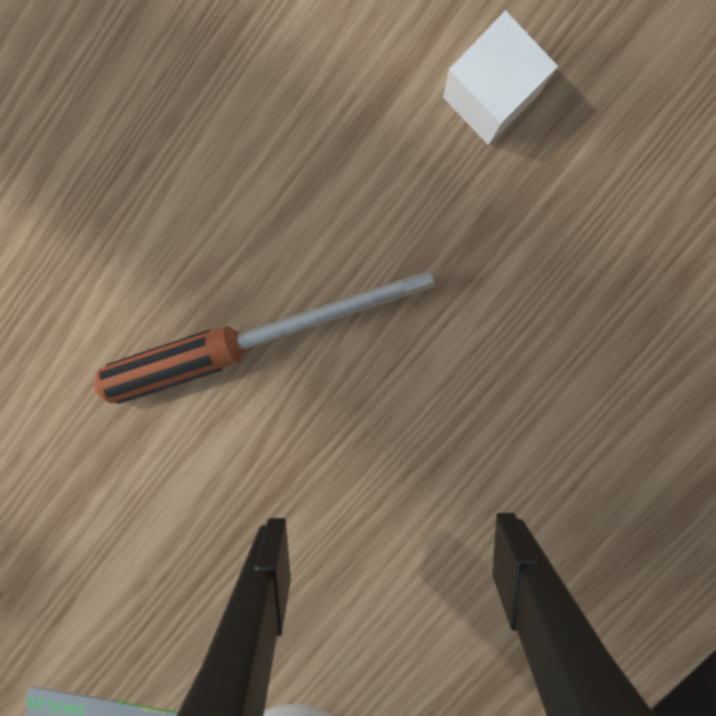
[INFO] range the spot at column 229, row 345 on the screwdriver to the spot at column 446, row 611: 12.9 cm.
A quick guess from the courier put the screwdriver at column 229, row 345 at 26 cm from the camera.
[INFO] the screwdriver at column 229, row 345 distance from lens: 17.5 cm.
